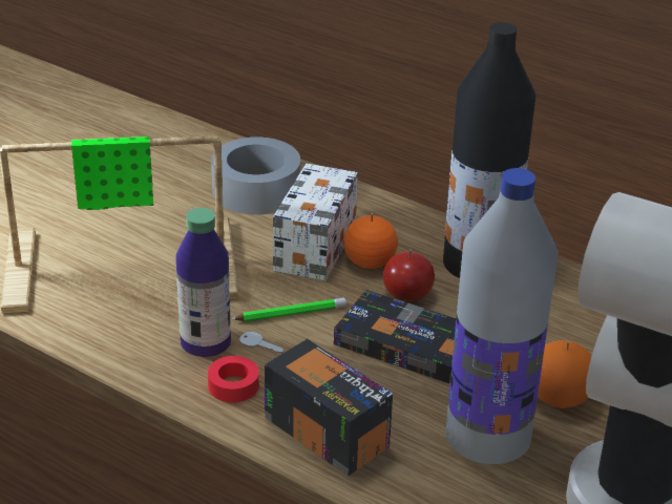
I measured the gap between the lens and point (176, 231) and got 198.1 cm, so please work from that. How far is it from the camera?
198.1 cm
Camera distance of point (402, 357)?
172.3 cm
